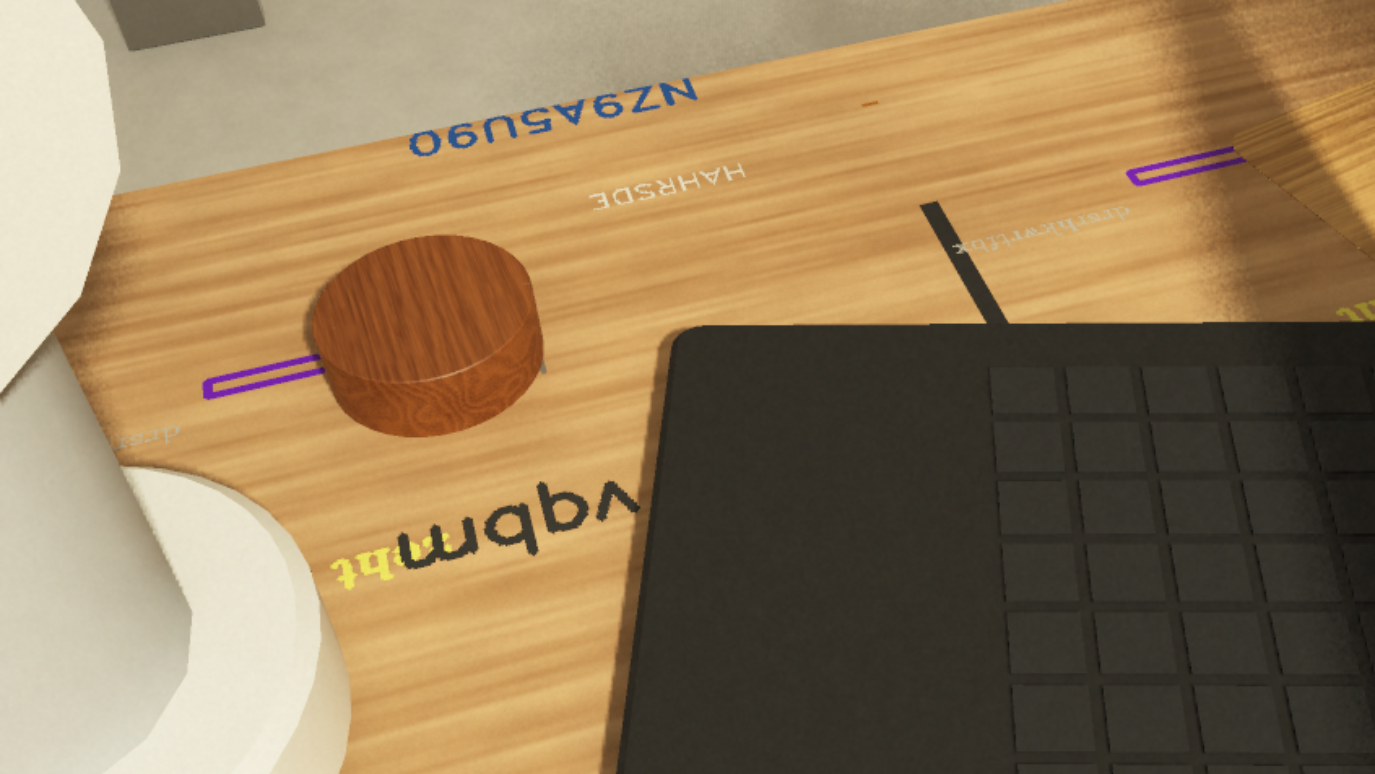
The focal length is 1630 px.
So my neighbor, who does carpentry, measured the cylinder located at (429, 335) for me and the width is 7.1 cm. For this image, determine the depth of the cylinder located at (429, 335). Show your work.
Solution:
Real size ≈ 7.1 cm (your figure)
Opposite edges: (325, 370), (534, 301)
Apparent size = √((534 - 325)² + (370 - 301)²) = 220 px
Distance = focal length × real size / apparent size = 1630 × 7.1 / 220 = 52.6 cm
